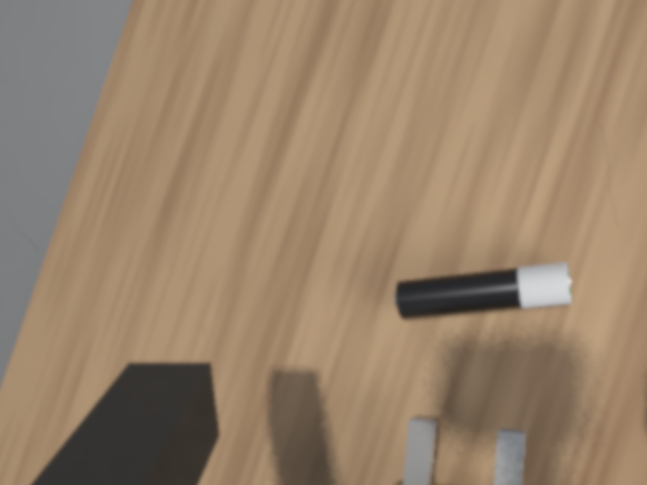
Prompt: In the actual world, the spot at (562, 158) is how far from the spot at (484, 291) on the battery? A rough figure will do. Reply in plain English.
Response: Straight-line distance, the spot at (484, 291) on the battery to the spot at (562, 158): 0.04 m.

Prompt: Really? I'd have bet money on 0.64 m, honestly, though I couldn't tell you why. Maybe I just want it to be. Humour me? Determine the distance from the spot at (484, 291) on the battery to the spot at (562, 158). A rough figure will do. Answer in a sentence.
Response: Measured in 3D, the distance from the spot at (484, 291) on the battery to the spot at (562, 158) is 0.04 m.

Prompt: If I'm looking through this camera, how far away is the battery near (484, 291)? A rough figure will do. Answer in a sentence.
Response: The battery near (484, 291) has a depth from the camera of 0.16 m.

